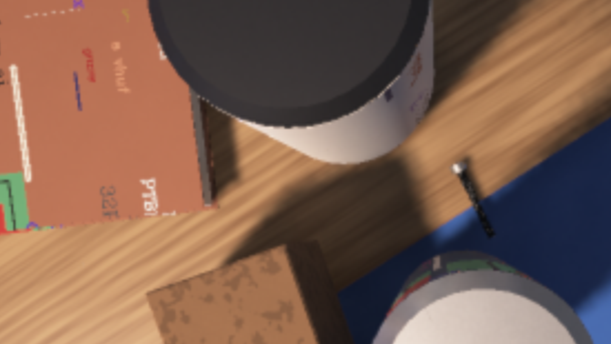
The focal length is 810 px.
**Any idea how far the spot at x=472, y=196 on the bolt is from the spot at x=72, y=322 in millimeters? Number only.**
161

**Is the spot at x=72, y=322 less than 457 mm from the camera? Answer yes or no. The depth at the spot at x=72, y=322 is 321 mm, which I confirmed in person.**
yes

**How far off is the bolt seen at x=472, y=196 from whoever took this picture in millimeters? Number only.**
295

